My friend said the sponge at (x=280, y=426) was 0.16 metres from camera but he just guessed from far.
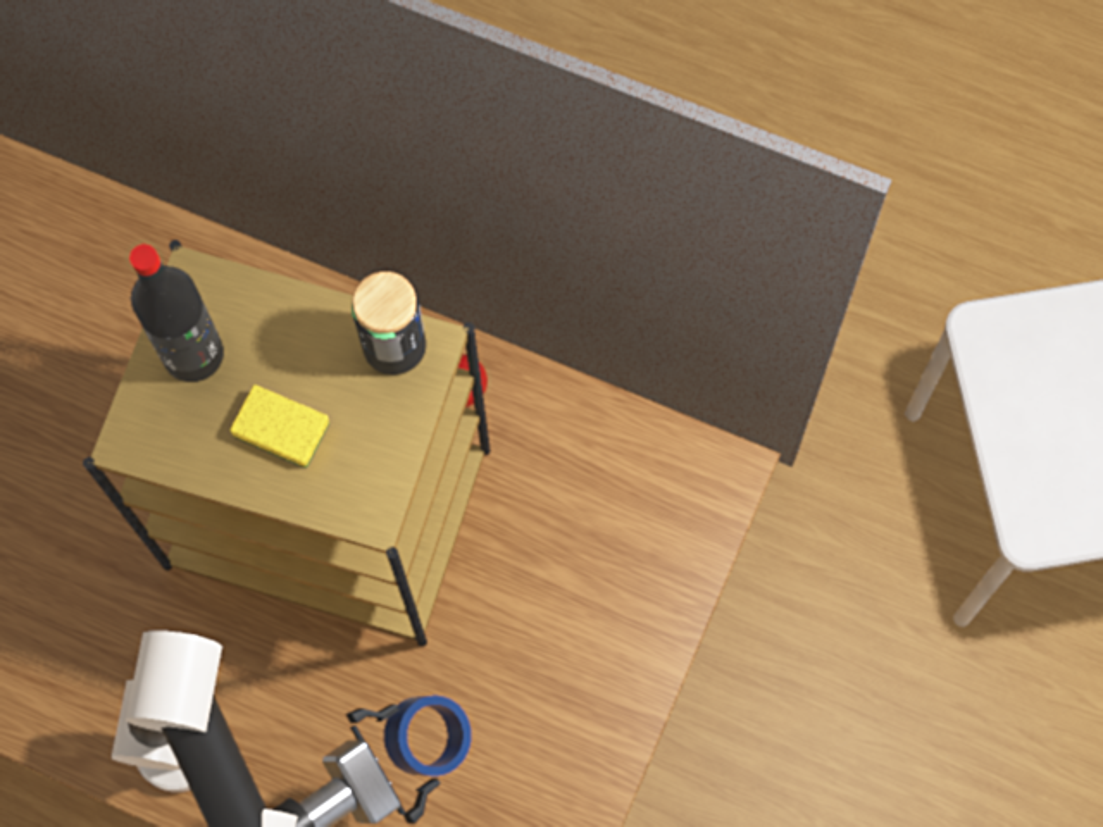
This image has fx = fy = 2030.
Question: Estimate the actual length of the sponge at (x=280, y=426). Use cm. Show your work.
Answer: Depth ≈ 242.2 cm
Opposite edges: (242, 410), (318, 443)
Span in the image = √((318 − 242)² + (443 − 410)²) = 83 px
Actual span = depth × span in the image ÷ focal length = 242.2 × 83 ÷ 2030 = 9.9 cm
